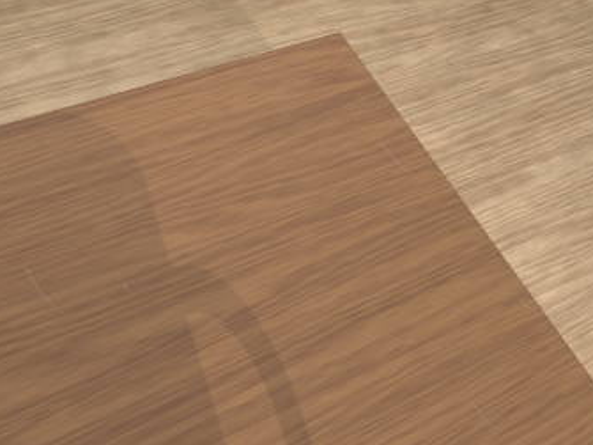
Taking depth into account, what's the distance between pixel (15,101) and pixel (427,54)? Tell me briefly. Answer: A string stretched from pixel (15,101) to pixel (427,54) would measure 28.4 inches.
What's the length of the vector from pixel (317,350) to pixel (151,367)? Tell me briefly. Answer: As the crow flies, pixel (317,350) to pixel (151,367) is 2.8 inches.
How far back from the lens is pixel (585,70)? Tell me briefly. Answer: The distance between the lens and pixel (585,70) is 59.2 inches.
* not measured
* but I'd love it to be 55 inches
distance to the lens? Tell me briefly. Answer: The camera is separated from pixel (585,70) by 59.2 inches.
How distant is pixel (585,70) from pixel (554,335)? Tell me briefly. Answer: The segment joining pixel (554,335) and pixel (585,70) has a length of 50.3 inches.
